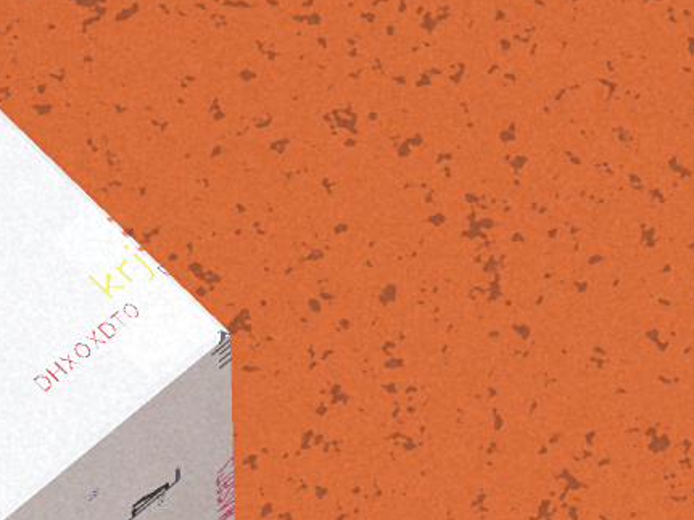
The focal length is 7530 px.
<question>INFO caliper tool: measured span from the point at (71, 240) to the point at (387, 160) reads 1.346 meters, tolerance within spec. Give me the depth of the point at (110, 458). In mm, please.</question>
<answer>937</answer>
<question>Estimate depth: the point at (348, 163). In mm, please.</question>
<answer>2286</answer>
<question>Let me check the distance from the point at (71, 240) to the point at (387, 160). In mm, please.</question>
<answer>1346</answer>
